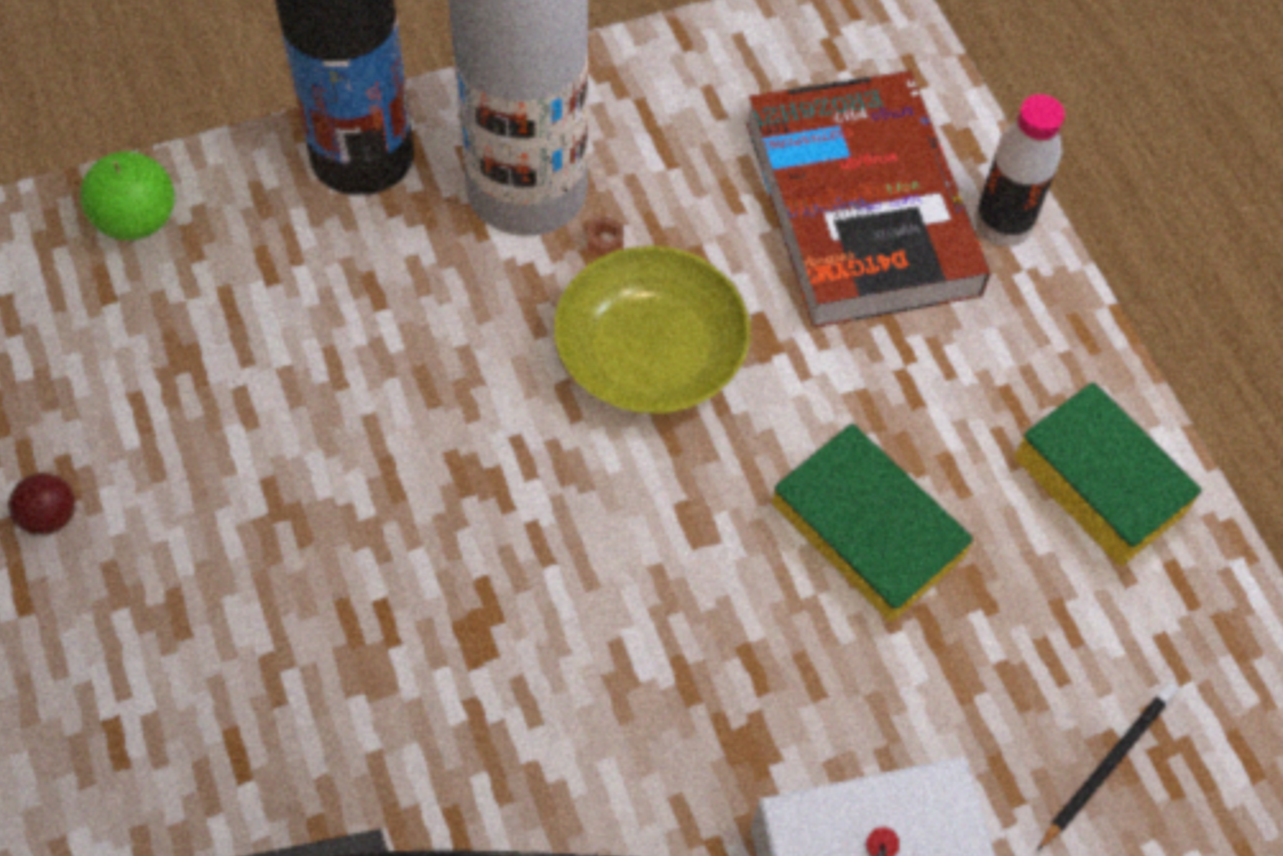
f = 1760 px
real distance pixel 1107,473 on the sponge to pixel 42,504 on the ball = 68 cm
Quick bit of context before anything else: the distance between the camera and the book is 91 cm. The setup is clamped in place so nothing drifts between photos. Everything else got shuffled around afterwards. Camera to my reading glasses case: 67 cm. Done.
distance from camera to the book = 91 cm
